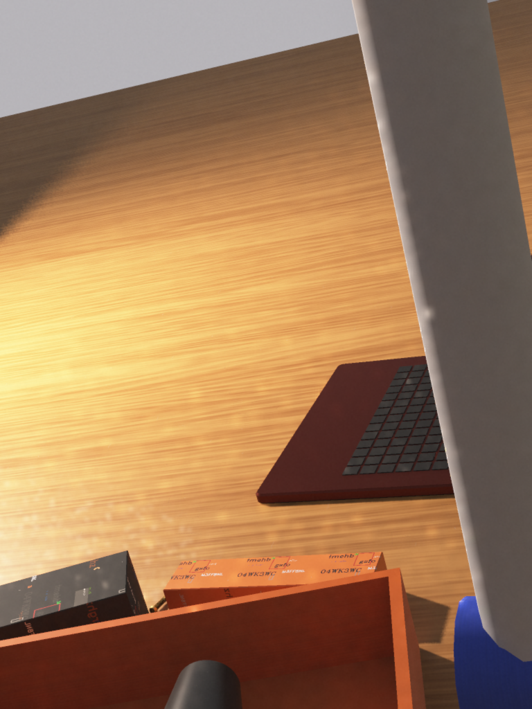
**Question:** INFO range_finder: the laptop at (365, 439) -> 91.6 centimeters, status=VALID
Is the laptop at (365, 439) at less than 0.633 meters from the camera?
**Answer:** nope

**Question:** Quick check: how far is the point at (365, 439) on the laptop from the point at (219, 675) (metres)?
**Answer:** 0.335 meters

